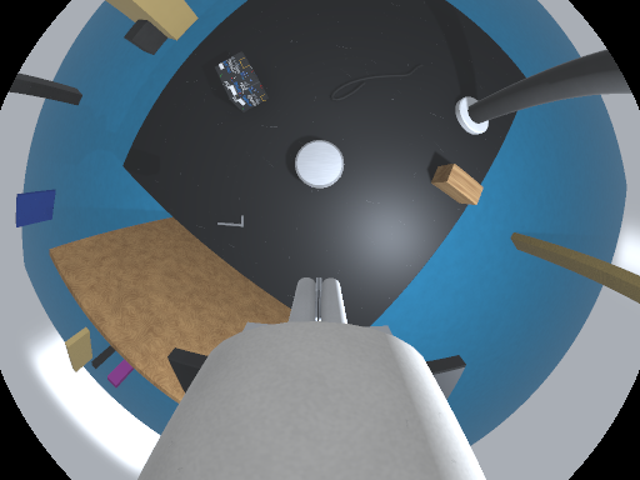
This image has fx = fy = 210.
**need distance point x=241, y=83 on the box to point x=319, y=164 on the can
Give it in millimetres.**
roughly 205 mm

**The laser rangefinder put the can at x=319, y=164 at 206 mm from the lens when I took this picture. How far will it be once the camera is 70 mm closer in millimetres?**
136 mm

